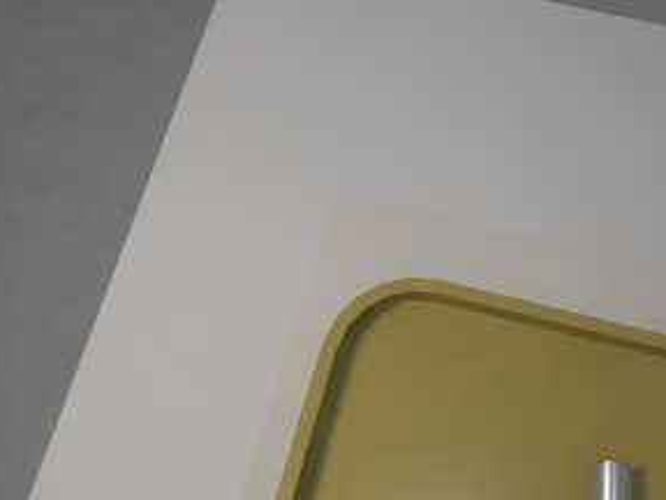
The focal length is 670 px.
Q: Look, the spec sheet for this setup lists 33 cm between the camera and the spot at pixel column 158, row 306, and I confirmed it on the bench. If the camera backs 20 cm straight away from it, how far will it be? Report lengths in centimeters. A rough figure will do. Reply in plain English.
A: It works out to 53 cm.
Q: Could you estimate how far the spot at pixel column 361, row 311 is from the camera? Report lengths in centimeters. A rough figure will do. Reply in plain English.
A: The camera depth at the spot at pixel column 361, row 311 is 30 cm.
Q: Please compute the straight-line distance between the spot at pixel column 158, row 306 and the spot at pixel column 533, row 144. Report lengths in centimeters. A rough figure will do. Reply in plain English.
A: The segment joining the spot at pixel column 158, row 306 and the spot at pixel column 533, row 144 has a length of 20 cm.
